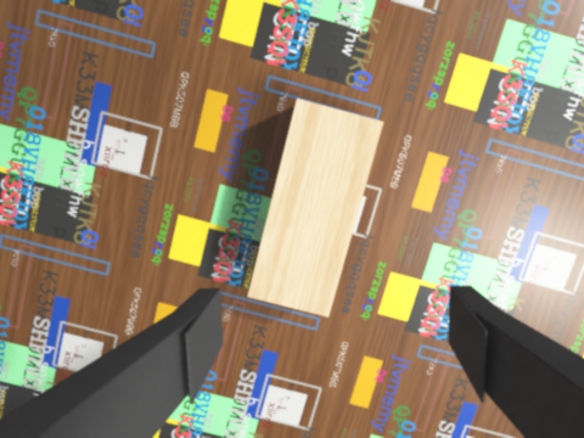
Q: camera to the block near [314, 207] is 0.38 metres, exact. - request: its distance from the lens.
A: 0.38 metres
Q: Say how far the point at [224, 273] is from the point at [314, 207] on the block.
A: 0.126 metres
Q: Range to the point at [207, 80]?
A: 0.429 metres
